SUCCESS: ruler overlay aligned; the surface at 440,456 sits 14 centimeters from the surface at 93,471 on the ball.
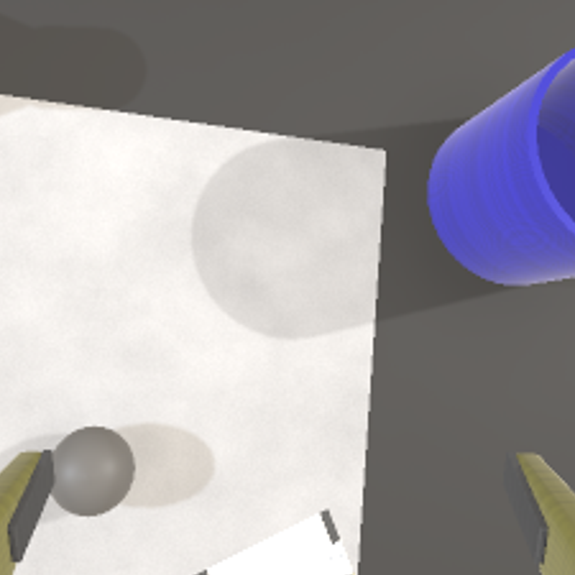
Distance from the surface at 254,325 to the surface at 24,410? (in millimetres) roughly 92 millimetres
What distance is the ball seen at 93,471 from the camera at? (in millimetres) roughly 268 millimetres
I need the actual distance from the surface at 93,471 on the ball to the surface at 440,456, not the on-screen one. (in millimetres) 140 millimetres
